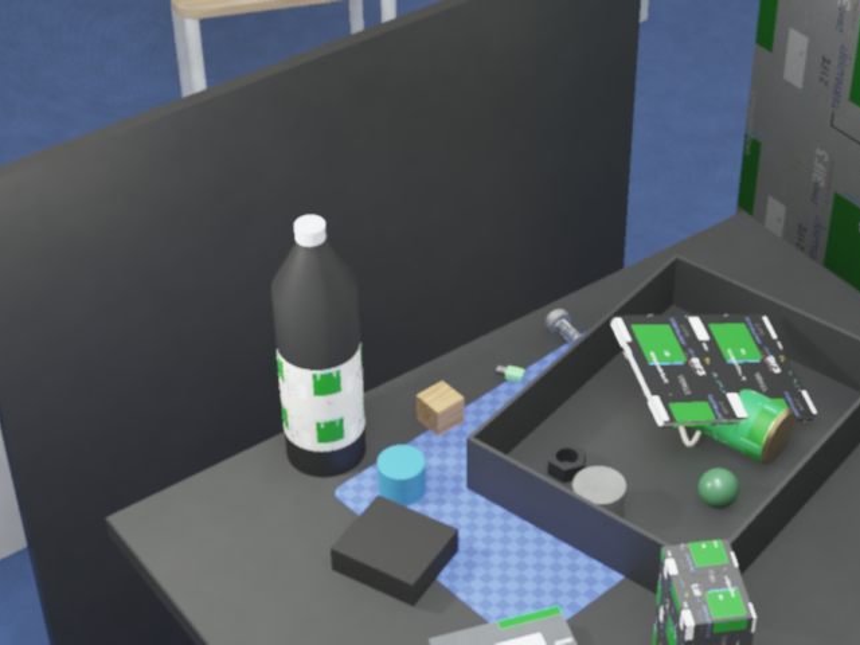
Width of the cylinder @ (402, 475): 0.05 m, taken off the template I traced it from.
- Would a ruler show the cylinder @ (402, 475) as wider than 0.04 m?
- Yes.
